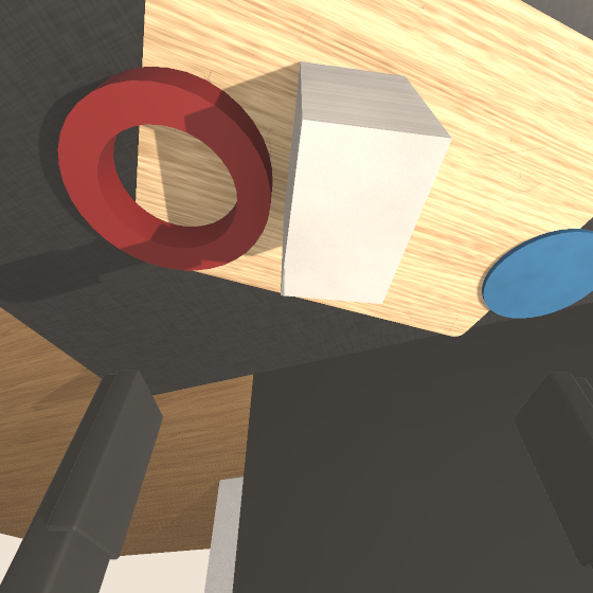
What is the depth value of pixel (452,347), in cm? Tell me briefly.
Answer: About 66 centimeters from the camera.
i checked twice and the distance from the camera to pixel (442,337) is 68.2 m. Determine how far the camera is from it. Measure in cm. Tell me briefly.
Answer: I think there's been a mix-up: it looks like 68.2 centimeters, not 68.2 m.
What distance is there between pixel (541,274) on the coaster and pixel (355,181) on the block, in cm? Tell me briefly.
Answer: Somewhere around 21.4 centimeters.
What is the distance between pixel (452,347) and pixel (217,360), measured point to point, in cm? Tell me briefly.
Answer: Roughly 47.4 centimeters.
